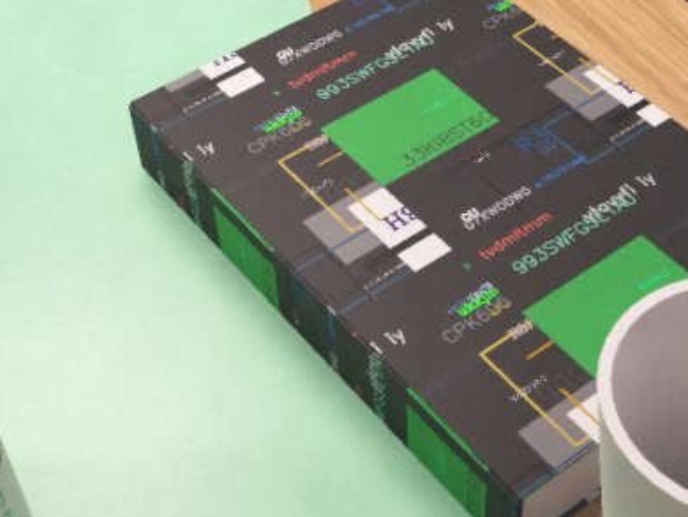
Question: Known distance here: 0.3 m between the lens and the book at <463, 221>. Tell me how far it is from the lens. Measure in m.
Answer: 0.3 m

